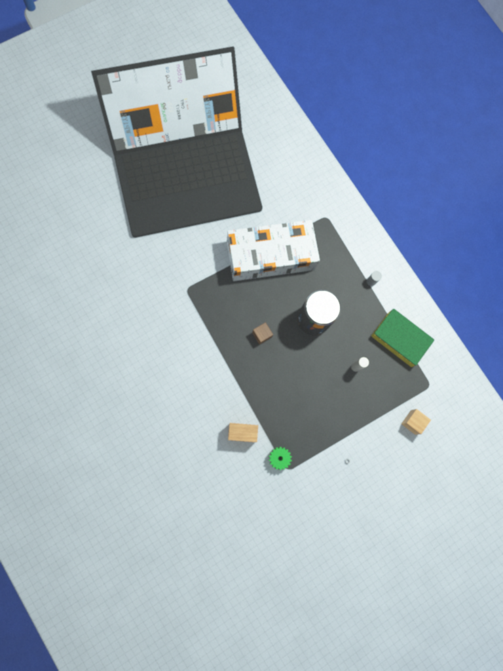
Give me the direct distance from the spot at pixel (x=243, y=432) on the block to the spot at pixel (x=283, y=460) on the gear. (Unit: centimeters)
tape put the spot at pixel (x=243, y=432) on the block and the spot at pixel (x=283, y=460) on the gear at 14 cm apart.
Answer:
14
